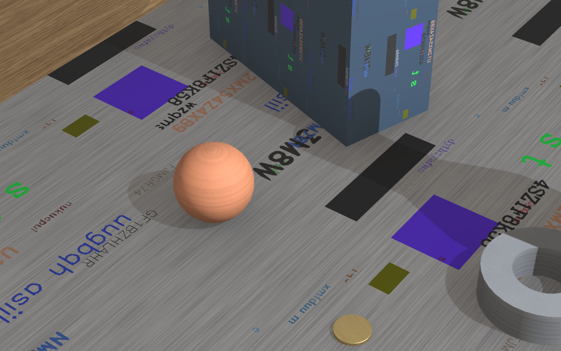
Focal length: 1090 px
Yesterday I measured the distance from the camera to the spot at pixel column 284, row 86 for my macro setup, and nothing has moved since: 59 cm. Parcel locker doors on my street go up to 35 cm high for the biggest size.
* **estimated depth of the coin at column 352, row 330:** 45.9 cm
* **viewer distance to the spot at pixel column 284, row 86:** 59 cm
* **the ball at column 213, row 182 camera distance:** 49 cm
